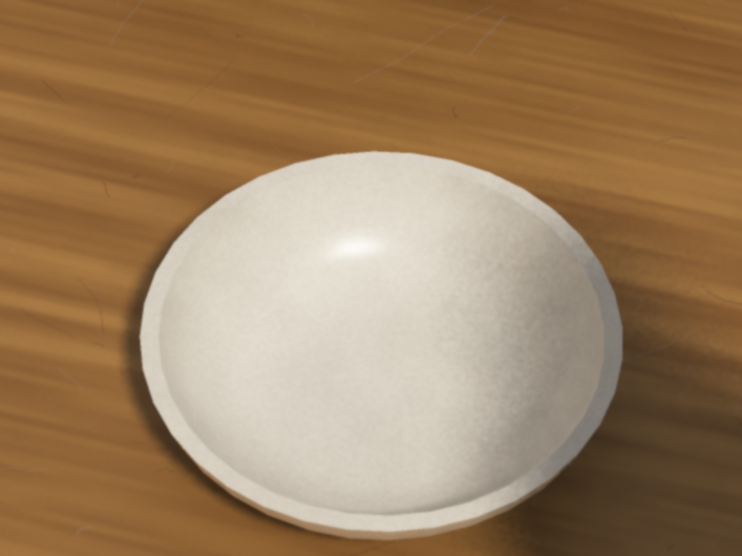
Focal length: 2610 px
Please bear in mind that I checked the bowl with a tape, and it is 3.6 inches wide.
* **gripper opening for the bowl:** 3.6 inches
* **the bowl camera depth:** 20.5 inches
